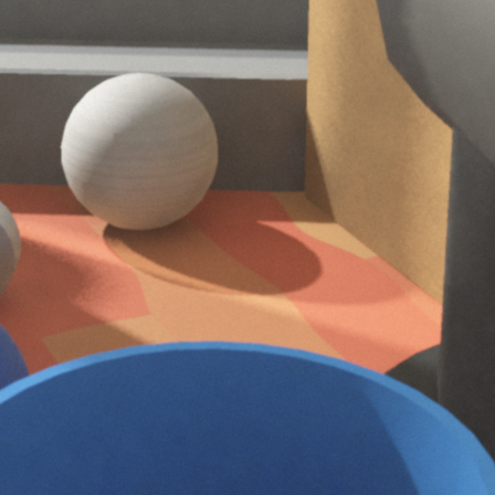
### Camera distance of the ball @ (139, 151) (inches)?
18.5 inches

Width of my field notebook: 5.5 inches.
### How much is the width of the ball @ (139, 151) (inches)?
2.2 inches

